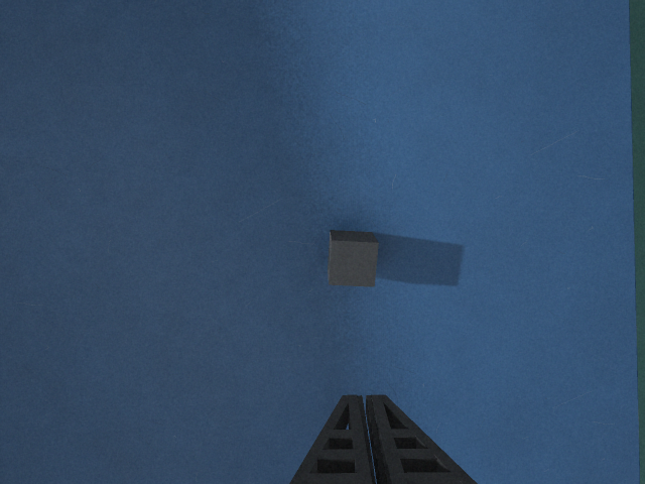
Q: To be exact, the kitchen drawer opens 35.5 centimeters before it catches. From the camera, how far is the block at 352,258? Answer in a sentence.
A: It's about 20.8 centimeters away.
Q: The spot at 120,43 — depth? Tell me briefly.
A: Maybe 20.3 centimeters.
